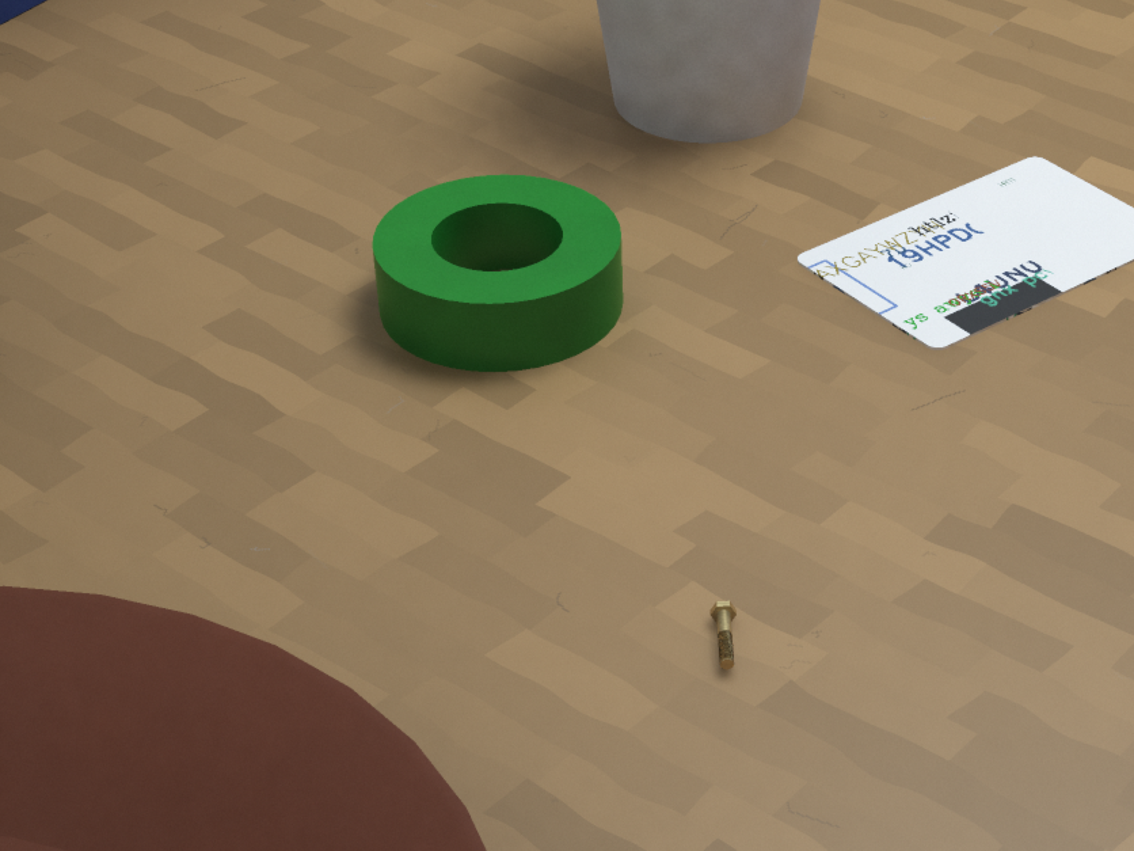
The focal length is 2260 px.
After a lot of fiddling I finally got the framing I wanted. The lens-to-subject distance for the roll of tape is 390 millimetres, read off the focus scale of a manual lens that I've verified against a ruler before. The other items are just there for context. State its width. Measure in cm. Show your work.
Depth: about 39.0 cm (given)
Endpoints: (376, 273), (621, 273)
Apparent span = 621 - 376 = 245 px
True span = depth * apparent span / focal length = 39.0 * 245 / 2260 = 4.2 cm
